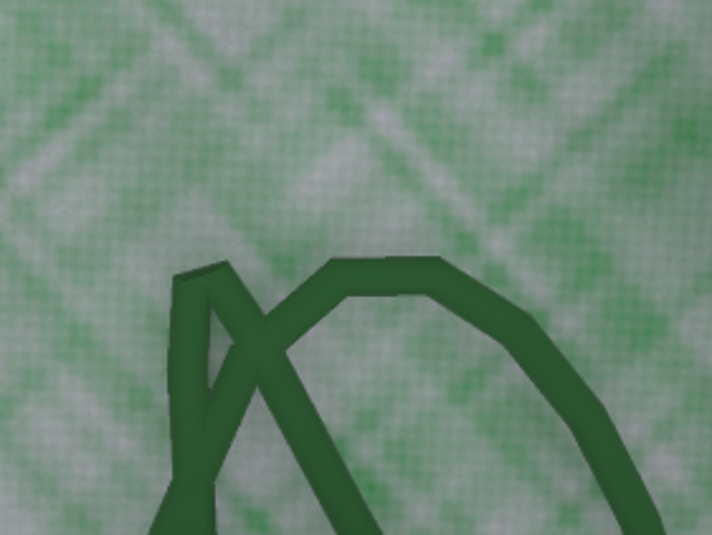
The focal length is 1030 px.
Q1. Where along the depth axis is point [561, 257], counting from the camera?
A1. roughly 0.125 m

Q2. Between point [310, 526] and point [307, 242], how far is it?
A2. roughly 0.034 m

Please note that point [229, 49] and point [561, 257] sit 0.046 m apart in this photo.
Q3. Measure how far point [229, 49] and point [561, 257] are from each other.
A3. 0.046 m

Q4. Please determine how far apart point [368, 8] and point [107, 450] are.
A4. roughly 0.06 m

